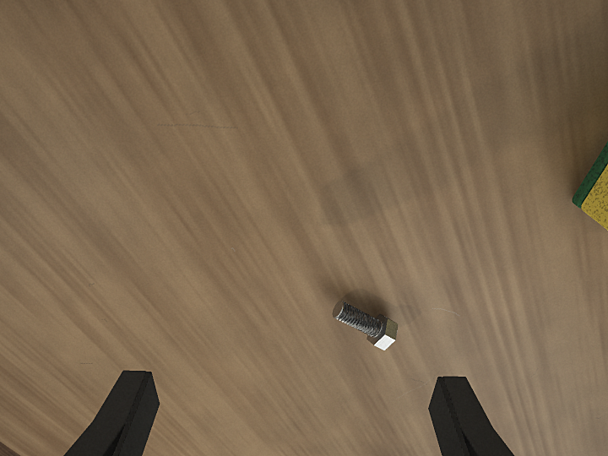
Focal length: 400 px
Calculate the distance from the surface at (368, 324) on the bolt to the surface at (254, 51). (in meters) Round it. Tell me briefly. approx 0.14 metres
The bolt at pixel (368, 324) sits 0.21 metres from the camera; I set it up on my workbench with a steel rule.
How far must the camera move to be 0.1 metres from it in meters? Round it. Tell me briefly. Going by the figure you gave, it's 0.11 metres.
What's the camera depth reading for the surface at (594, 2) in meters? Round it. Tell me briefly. That's 0.14 metres.
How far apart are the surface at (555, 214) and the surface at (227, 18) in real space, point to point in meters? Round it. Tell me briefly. It comes to 0.17 metres.
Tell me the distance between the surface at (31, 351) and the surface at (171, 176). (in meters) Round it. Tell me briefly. 0.15 metres
